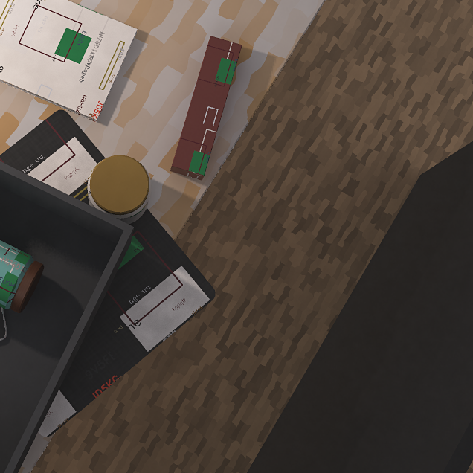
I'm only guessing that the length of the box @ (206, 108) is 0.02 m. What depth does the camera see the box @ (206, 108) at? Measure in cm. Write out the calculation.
Actual size ≈ 20.3 cm
Opposite edges: (186, 175), (226, 40)
Size in the image = √((226 − 186)² + (175 − 40)²) = 141 px
Focal length ≈ 1090 px
Depth = focal length × actual size ÷ size in the image = 1090 × 20.3 ÷ 141 = 156.9 cm
